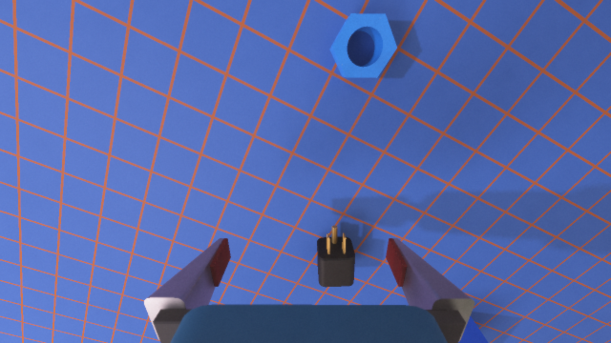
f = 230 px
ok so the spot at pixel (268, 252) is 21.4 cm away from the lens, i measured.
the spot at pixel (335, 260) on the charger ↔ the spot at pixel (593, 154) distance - 21.3 cm
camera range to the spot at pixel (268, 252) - 21.4 cm
